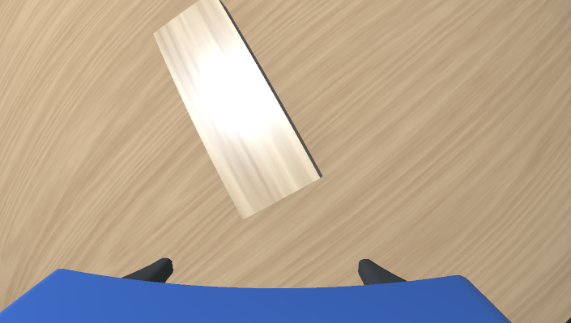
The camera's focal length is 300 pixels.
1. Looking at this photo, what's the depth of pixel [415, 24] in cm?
13.4 cm.
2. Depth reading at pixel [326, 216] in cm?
14.2 cm.
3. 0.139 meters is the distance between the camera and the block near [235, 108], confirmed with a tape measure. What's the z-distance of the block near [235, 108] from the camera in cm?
13.9 cm.
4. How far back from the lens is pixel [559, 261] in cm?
12.6 cm.
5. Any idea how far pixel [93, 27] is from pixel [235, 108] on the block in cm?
14.9 cm.
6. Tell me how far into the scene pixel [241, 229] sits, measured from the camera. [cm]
16 cm.
